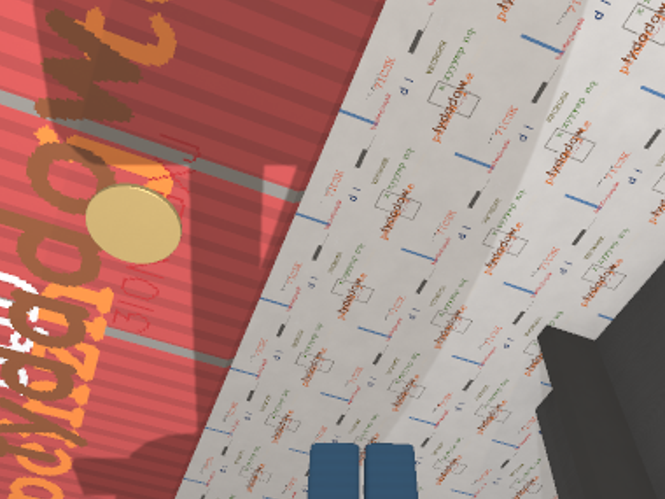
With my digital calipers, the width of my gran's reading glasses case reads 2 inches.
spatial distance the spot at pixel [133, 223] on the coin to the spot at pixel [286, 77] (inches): 2.3
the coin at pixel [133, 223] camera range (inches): 7.2
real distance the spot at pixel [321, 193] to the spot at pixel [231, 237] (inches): 42.8
